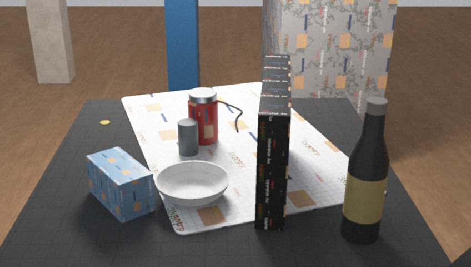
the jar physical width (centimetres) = 6.3
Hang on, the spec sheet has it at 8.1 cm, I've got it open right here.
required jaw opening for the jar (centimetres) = 8.1
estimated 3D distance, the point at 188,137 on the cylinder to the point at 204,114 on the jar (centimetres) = 8.3
